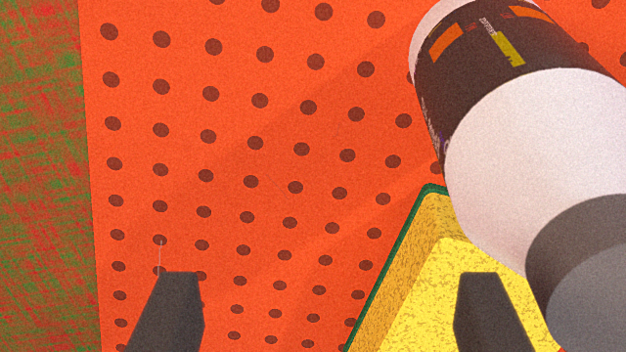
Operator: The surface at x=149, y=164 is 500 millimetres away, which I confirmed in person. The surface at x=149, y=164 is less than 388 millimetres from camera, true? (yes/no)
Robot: No.
